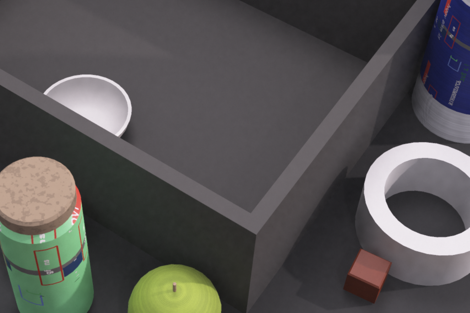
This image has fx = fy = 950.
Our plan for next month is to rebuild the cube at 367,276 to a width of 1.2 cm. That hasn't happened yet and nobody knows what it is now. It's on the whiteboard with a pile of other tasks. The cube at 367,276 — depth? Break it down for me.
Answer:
Actual size: about 2.8 cm
Opposite edges: (350, 268), (383, 283)
Size in pixels = sqrt((383 - 350)^2 + (283 - 268)^2) = 36 px
Depth = focal length * actual size / size in pixels = 950 * 2.8 / 36 = 73.9 cm
